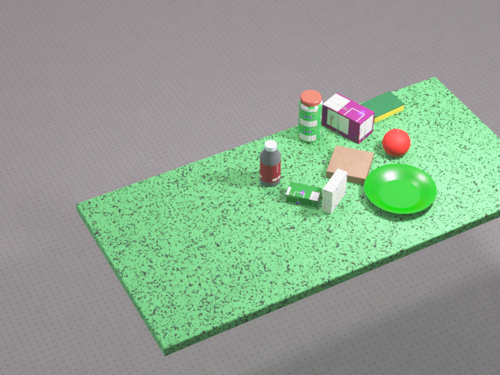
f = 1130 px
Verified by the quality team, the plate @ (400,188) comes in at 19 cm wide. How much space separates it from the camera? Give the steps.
Real span ≈ 19.0 cm (from the question)
Endpoints: (364, 188), (436, 188)
Span in the image = 436 - 364 = 72 px
Distance = focal length · real span / span in the image = 1130 · 19.0 / 72 = 298.2 cm
